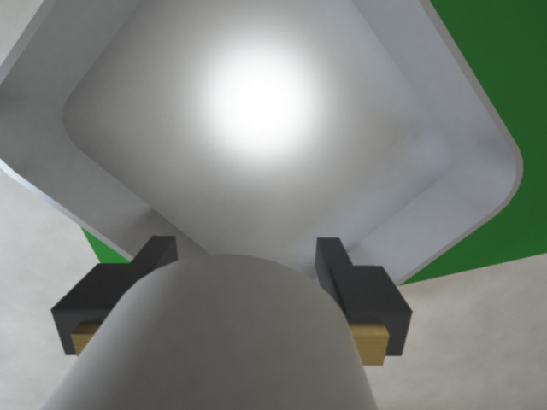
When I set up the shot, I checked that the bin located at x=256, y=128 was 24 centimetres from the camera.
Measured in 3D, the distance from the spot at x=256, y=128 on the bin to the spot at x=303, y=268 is 14.9 centimetres.
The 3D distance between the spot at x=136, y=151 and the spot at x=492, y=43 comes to 30.5 centimetres.
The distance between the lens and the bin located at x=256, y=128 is 24 centimetres.
